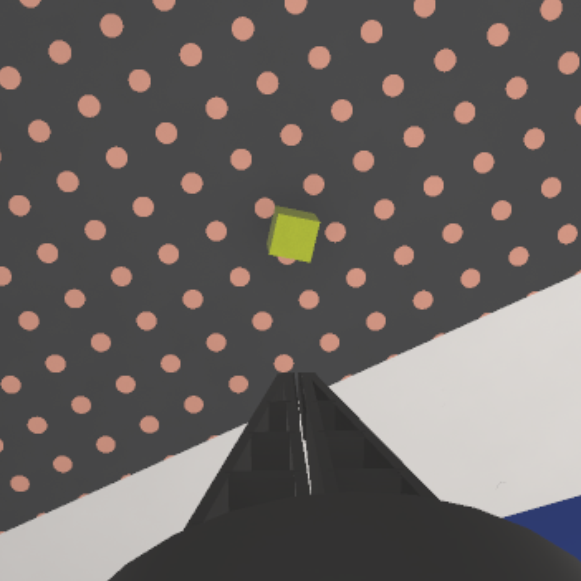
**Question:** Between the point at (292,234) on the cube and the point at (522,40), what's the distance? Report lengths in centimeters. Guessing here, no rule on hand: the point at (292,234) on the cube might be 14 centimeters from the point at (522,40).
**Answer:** 17.3

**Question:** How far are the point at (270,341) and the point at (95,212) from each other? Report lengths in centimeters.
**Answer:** 13.6

